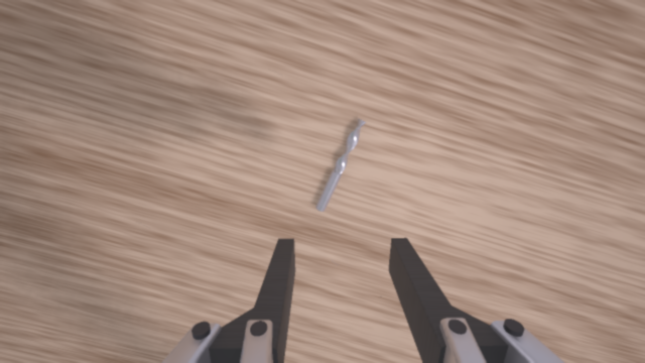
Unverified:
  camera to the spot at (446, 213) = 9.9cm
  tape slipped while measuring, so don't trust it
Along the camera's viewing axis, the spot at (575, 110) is 21.6cm out.
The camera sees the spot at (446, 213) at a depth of 24.8cm.
